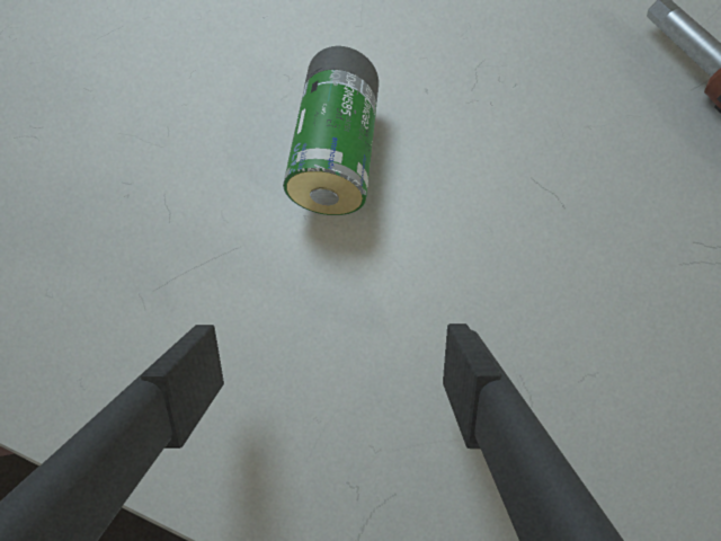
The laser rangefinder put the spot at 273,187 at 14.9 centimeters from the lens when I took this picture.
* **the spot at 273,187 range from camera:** 14.9 centimeters
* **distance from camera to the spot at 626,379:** 10.3 centimeters
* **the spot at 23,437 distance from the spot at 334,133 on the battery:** 17.1 centimeters
